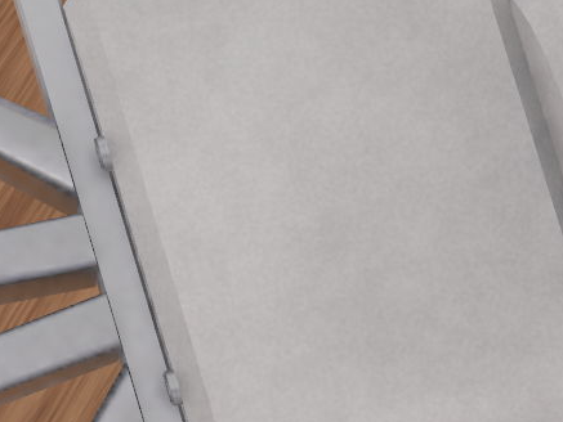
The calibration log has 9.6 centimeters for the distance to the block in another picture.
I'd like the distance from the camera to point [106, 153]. around 37.4 centimeters
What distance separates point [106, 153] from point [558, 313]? around 6.7 centimeters
